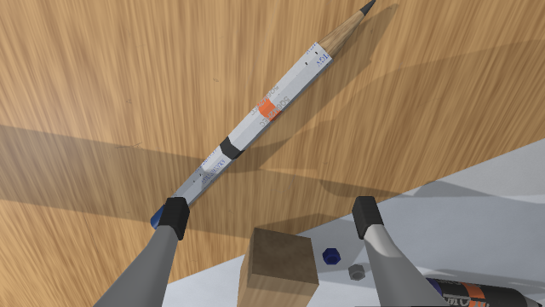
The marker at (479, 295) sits 175 millimeters from the camera.
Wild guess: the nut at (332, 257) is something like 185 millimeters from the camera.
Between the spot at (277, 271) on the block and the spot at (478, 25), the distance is 141 millimeters.
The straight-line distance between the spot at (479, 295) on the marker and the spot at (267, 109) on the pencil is 190 millimeters.
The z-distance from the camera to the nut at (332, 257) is 171 millimeters.
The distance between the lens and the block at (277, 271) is 136 millimeters.
